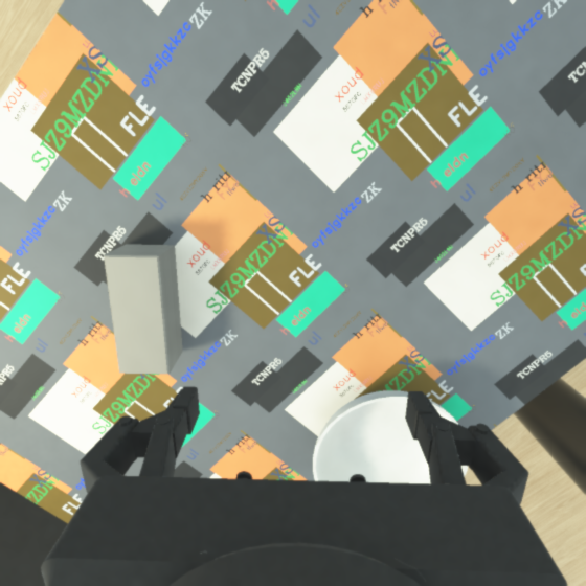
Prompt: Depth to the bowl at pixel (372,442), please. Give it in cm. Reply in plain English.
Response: I'd say 43.3 centimetres.

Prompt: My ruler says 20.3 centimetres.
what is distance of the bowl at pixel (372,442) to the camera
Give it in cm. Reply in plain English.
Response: It's 20.3 centimetres, as stated.

